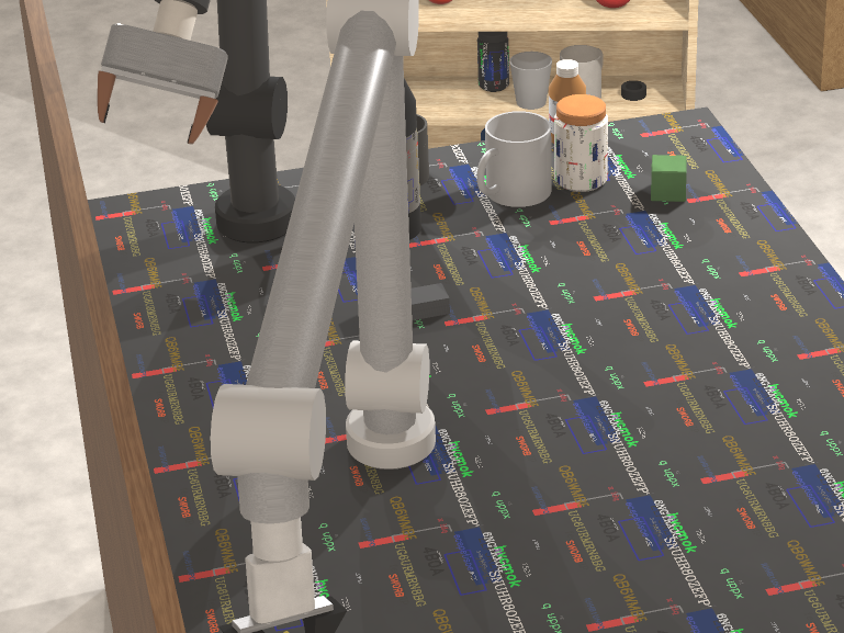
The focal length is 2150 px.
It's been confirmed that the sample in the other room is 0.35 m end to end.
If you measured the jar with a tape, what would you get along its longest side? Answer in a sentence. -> That's around 0.13 m.
